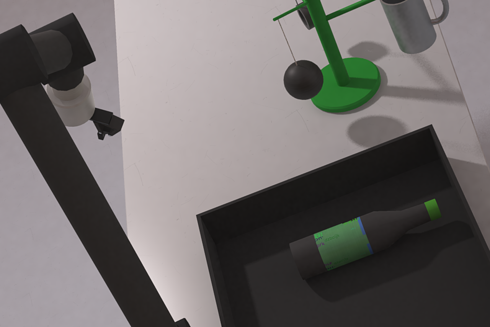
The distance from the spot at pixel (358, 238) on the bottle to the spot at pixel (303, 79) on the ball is 0.32 meters.
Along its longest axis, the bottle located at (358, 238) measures 0.23 meters.
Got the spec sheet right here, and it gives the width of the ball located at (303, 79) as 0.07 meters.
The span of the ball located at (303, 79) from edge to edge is 0.07 meters.
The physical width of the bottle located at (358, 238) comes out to 0.06 meters.
